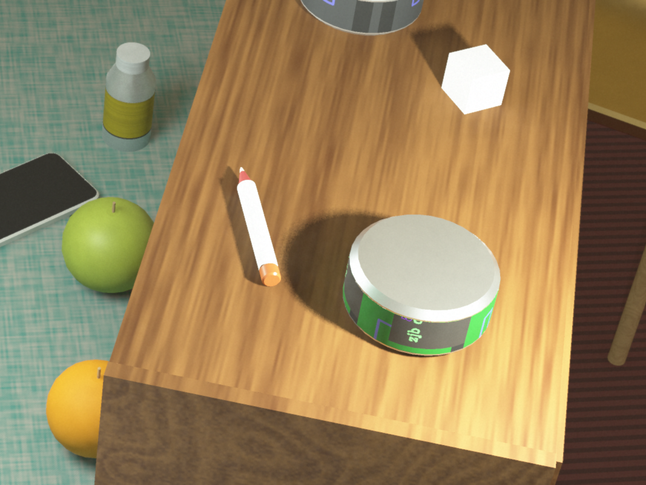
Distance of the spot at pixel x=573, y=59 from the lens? 128.2 cm.
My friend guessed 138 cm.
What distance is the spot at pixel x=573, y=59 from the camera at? 128.2 cm.
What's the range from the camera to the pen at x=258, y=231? 109.9 cm.
